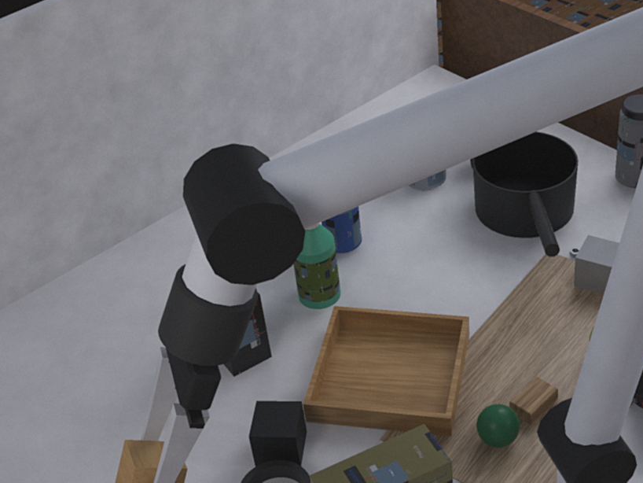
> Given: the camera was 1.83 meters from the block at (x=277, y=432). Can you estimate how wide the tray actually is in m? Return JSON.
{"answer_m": 0.27}
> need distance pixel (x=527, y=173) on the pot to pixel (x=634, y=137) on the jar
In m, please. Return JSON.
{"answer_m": 0.26}
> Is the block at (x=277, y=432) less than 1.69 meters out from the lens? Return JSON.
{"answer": false}
